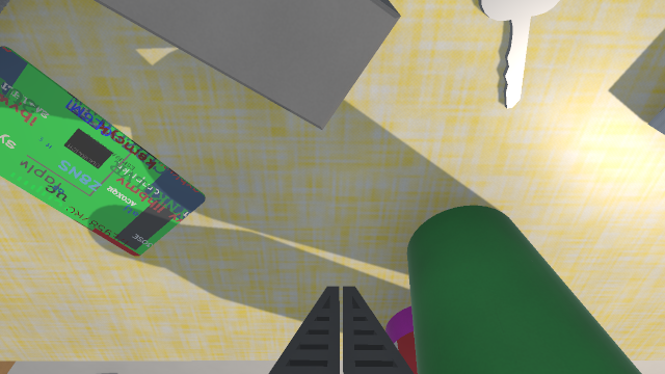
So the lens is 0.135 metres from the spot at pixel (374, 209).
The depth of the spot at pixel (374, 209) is 0.135 metres.
